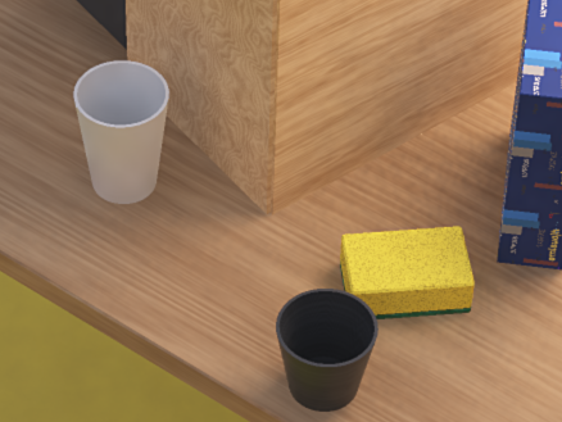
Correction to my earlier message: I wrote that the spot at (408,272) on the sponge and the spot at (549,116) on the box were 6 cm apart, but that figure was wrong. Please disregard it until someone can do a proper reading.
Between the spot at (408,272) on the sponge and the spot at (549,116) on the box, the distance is 20 cm.
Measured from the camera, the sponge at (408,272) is 212 cm away.
